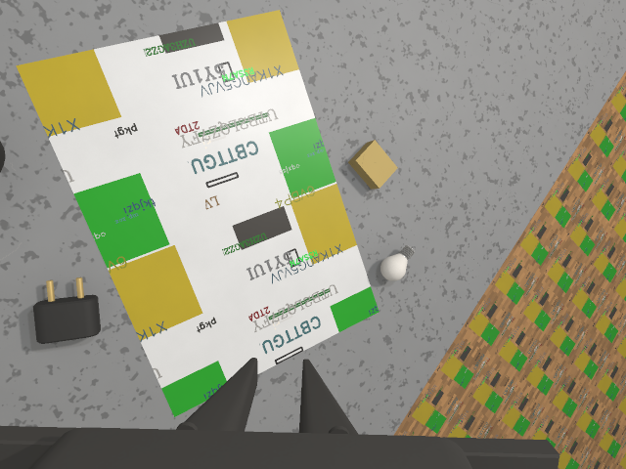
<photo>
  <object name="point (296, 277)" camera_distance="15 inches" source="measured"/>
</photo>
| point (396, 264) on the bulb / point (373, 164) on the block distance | 3.8 inches |
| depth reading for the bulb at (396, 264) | 15.5 inches |
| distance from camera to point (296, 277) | 15 inches |
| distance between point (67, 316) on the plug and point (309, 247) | 7.9 inches |
